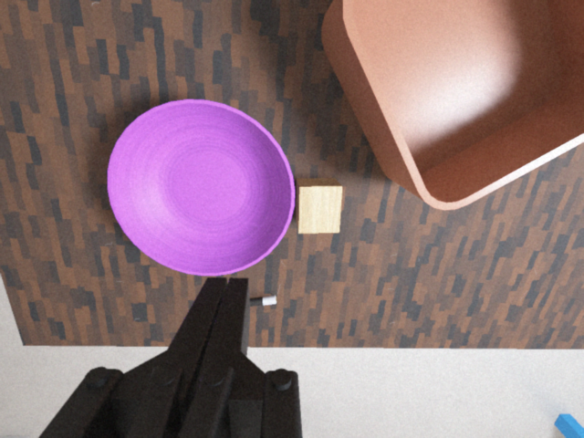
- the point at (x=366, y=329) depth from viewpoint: 42.4 centimeters
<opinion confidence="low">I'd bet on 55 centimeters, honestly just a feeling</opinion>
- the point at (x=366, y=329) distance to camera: 42.4 centimeters
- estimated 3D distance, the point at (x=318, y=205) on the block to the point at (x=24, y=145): 30.4 centimeters
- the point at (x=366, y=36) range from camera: 28.6 centimeters
